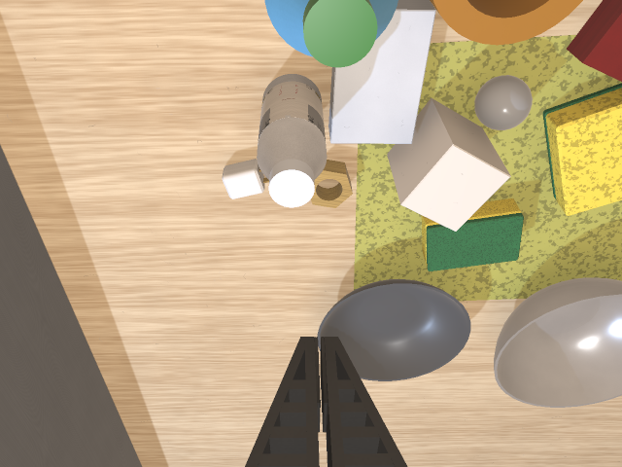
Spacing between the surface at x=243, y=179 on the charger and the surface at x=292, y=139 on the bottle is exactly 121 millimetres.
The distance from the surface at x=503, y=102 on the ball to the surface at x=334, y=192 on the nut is 163 millimetres.
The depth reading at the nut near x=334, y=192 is 479 millimetres.
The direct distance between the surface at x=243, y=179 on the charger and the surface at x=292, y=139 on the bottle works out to 121 millimetres.
